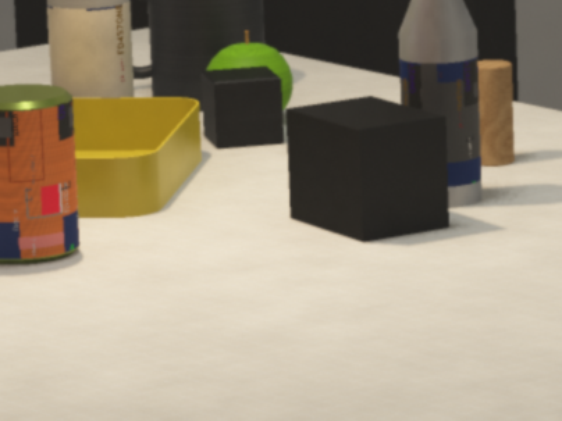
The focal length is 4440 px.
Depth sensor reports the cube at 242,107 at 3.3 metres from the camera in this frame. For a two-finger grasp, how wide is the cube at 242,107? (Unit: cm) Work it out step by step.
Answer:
Depth ≈ 330.0 cm (given)
Edge pixels: (204, 108), (281, 105)
Apparent size = √((281 - 204)² + (108 - 105)²) = 77 px
Real size = depth · apparent size / focal length = 330.0 · 77 / 4440 = 5.7 cm
